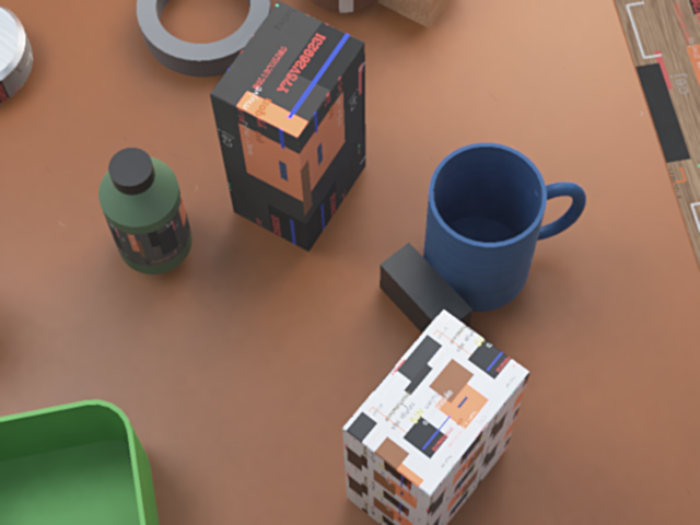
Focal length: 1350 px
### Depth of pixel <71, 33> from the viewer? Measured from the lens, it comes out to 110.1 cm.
110.1 cm

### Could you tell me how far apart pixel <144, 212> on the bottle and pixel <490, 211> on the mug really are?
approx. 25.8 cm

